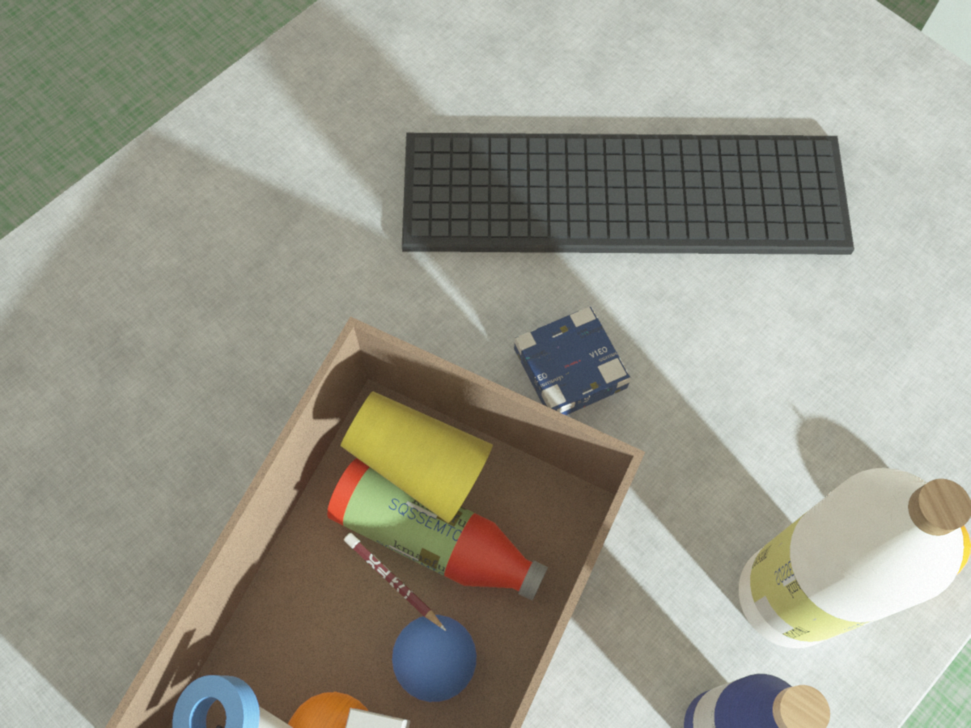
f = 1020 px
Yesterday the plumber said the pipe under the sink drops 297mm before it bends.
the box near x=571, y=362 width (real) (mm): 82
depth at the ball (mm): 779
